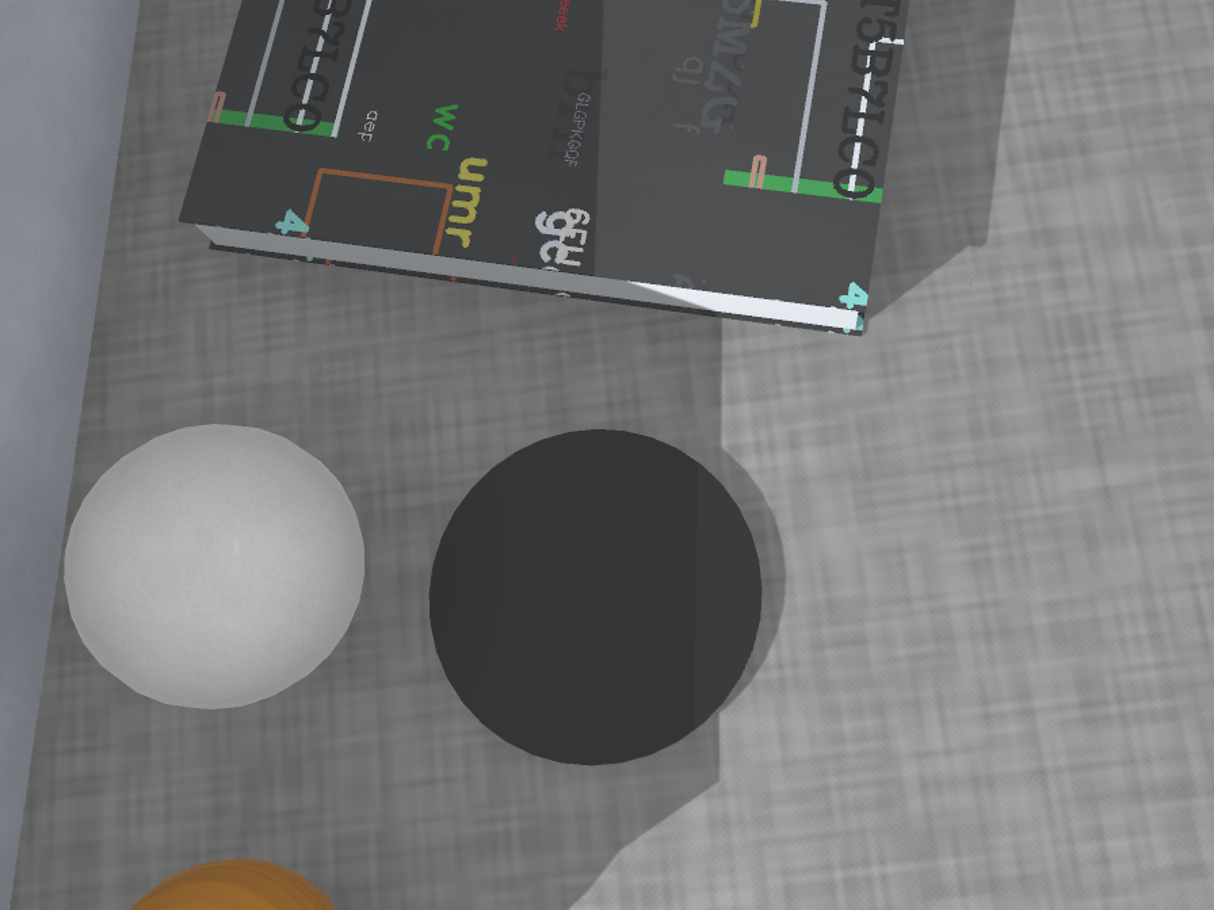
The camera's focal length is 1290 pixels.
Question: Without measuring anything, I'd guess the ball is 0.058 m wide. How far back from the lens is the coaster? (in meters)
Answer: 0.355 m.

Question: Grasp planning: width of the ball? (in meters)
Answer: 0.069 m.

